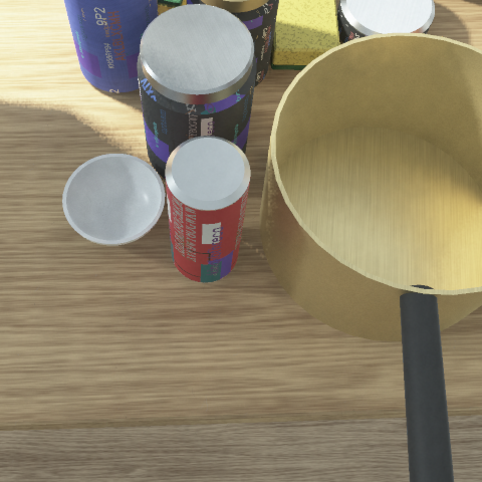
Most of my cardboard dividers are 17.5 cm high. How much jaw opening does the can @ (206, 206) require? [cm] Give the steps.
Depth ≈ 41.7 cm
Edges: (168, 203), (243, 215)
Size in pixels = sqrt((243 - 168)^2 + (215 - 203)^2) = 76 px
Focal length ≈ 650 px
Physical size = depth * size in pixels / focal length = 41.7 * 76 / 650 = 4.9 cm
